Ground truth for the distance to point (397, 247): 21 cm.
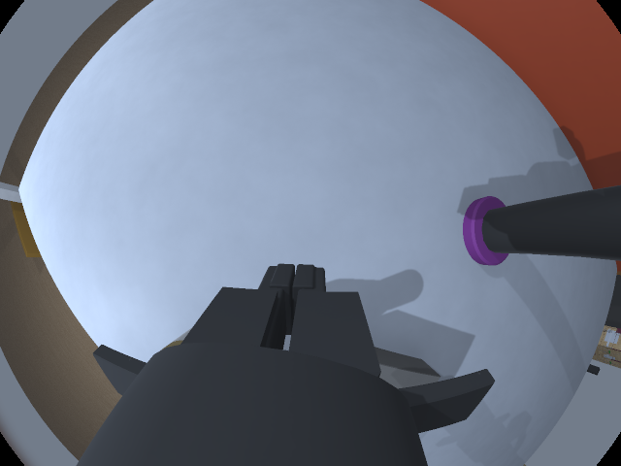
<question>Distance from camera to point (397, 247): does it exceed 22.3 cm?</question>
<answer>no</answer>
